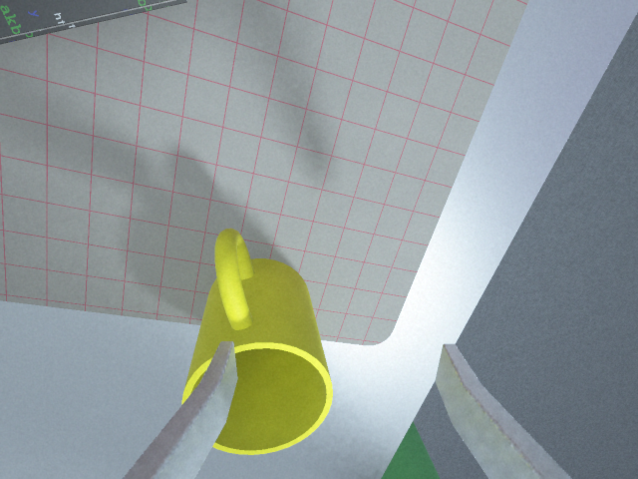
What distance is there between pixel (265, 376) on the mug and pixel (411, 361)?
12.3 centimeters

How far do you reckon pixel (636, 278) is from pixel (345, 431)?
135.3 centimeters

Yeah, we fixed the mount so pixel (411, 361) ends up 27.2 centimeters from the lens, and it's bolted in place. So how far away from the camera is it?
27.2 centimeters

